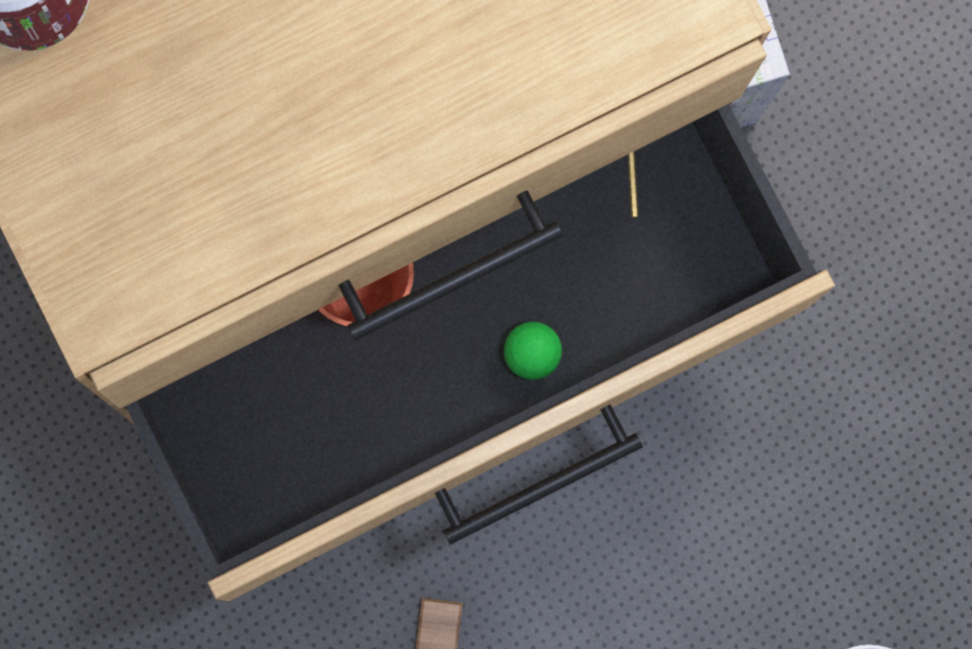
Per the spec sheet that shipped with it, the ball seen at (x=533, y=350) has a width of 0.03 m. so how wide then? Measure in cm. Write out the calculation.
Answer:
Actual size ≈ 3.0 cm (given)
So the width is 3.0 cm.
